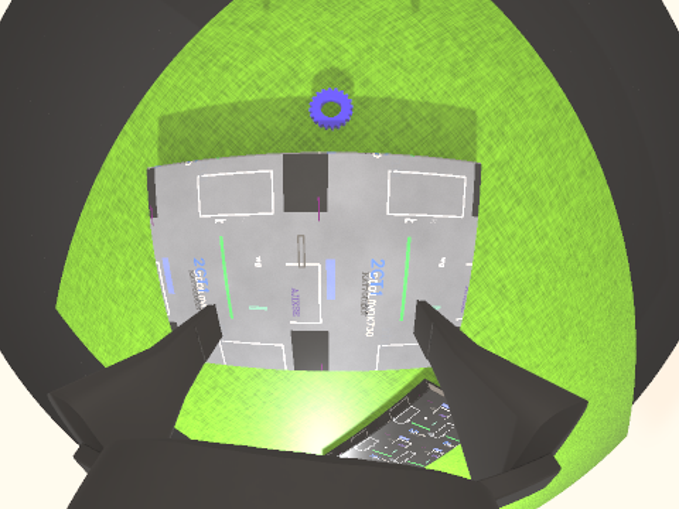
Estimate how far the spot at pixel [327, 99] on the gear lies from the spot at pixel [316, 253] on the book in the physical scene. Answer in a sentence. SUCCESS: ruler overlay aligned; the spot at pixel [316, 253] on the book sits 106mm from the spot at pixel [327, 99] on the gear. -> The straight-line distance between the spot at pixel [316, 253] on the book and the spot at pixel [327, 99] on the gear is 106mm.
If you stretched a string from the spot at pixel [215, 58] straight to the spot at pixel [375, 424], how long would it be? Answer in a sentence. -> The vector from the spot at pixel [215, 58] to the spot at pixel [375, 424] has a length of 368mm.
